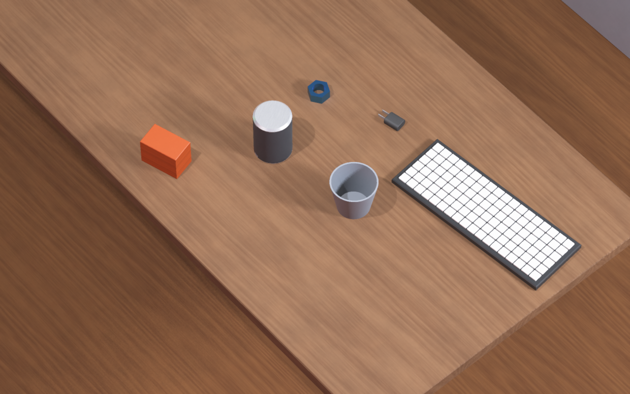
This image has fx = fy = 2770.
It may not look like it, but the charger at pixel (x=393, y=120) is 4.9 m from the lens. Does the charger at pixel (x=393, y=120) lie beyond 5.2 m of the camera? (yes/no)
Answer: no
